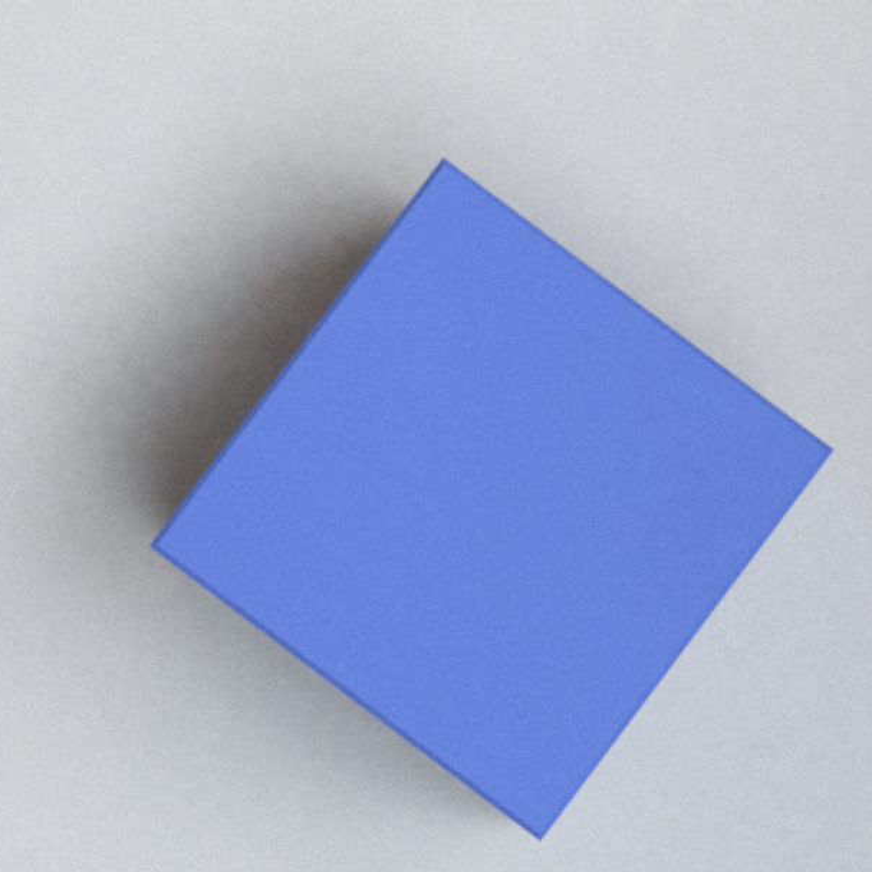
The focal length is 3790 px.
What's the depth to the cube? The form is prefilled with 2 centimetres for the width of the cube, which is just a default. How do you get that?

Physical span ≈ 5.7 cm
Opposite edges: (296, 352), (686, 644)
Span in pixels = √((686 - 296)² + (644 - 352)²) = 487 px
Distance = focal length · physical span / span in pixels = 3790 · 5.7 / 487 = 44.4 cm
